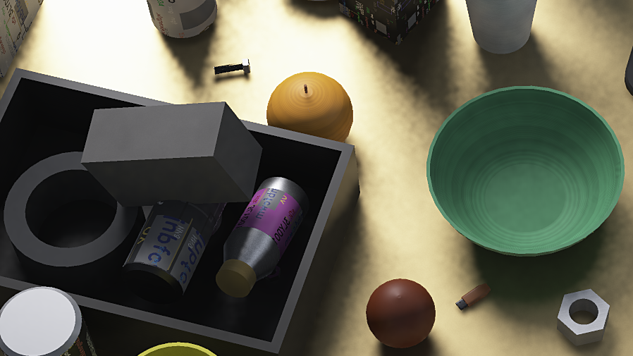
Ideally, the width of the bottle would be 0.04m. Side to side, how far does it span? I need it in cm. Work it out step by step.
Depth ≈ 161.4 cm
Edge pixels: (236, 223), (283, 252)
Apparent size = √((283 - 236)² + (252 - 223)²) = 55 px
Focal length ≈ 1980 px
Actual size = depth · apparent size / focal length = 161.4 · 55 / 1980 = 4.5 cm
